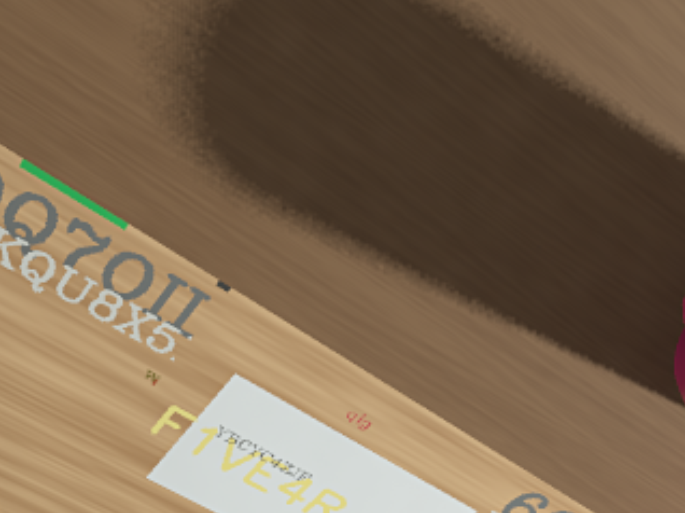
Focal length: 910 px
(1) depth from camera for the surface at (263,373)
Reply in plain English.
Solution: The surface at (263,373) sits 323 mm from the camera.
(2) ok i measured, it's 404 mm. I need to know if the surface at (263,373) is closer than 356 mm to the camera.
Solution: nope
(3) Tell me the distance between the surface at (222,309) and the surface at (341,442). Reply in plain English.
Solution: As the crow flies, the surface at (222,309) to the surface at (341,442) is 90 mm.
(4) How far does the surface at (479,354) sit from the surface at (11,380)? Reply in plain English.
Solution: As the crow flies, the surface at (11,380) to the surface at (479,354) is 210 mm.
